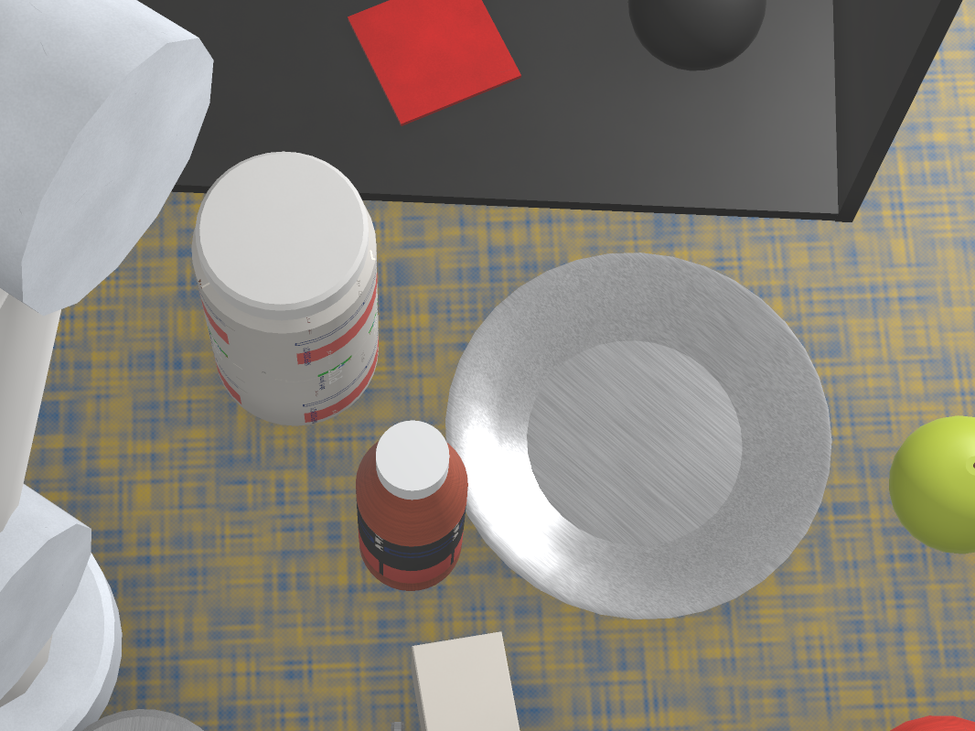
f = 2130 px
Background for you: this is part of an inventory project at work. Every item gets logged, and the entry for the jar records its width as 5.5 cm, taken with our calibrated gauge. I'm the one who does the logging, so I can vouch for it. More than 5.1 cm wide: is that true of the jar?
yes
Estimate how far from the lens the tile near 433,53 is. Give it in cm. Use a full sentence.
The distance from the camera to the tile near 433,53 is 77.3 cm.
